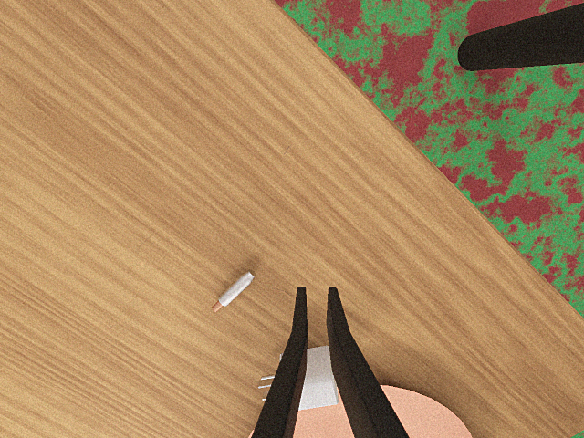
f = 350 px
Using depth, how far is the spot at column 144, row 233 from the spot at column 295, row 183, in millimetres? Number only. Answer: 114
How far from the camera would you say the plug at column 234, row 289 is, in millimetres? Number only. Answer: 255
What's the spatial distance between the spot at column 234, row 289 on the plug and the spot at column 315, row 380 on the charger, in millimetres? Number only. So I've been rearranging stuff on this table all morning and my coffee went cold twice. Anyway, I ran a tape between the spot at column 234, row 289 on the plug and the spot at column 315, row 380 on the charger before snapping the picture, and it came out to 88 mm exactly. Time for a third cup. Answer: 88
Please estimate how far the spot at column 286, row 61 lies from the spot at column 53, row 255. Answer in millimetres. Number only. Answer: 217
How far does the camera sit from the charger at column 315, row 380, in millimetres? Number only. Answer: 252
